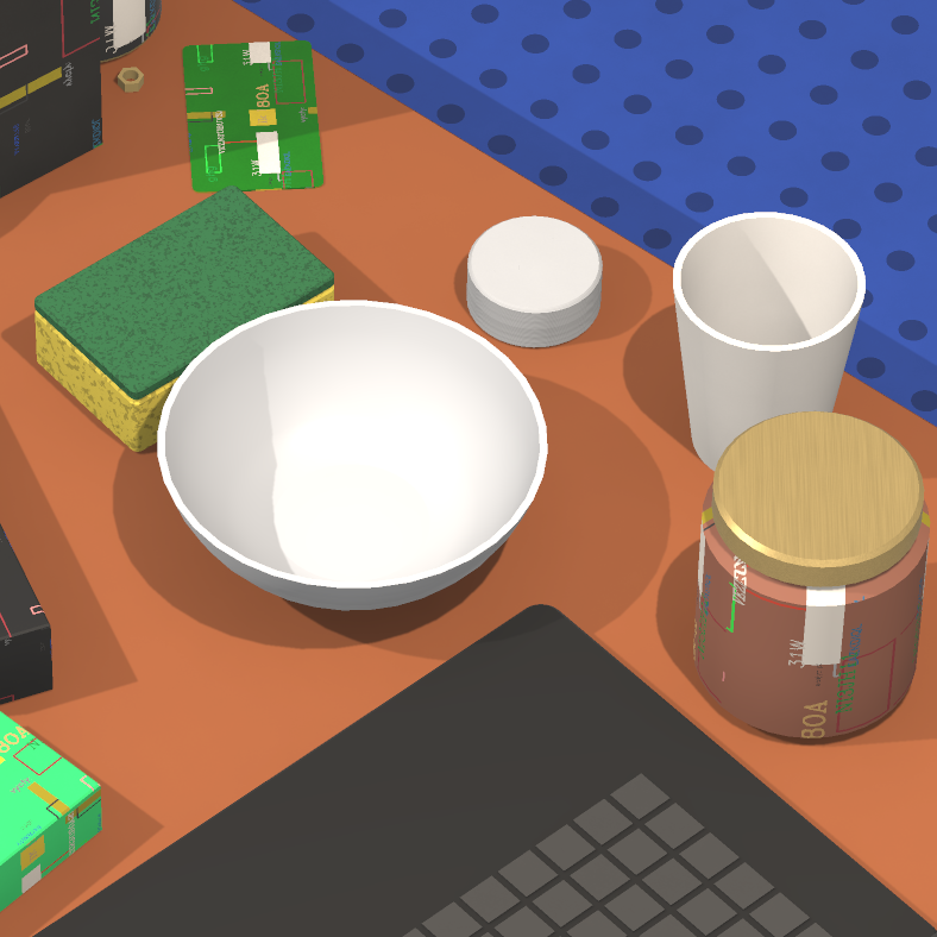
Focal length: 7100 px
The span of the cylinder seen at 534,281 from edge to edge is 0.05 meters.
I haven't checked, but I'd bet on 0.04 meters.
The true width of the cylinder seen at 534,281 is 0.05 meters.
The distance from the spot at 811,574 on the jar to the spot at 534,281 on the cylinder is 0.25 meters.
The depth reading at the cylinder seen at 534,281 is 2.84 meters.
